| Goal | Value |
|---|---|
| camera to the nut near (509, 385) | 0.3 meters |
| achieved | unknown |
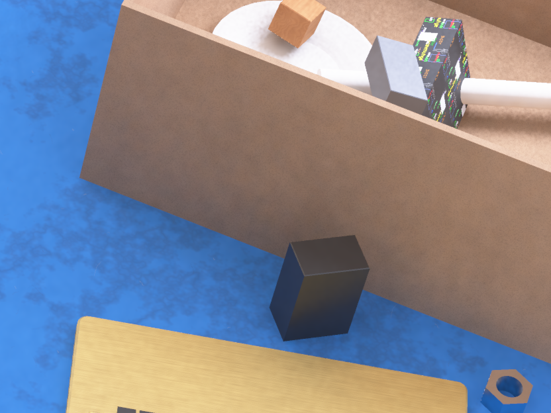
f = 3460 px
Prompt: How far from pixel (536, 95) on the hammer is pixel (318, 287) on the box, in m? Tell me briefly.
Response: The distance is about 0.38 metres.

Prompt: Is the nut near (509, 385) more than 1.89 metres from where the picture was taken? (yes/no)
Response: yes

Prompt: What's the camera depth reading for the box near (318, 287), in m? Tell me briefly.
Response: Its depth is about 3 metres.

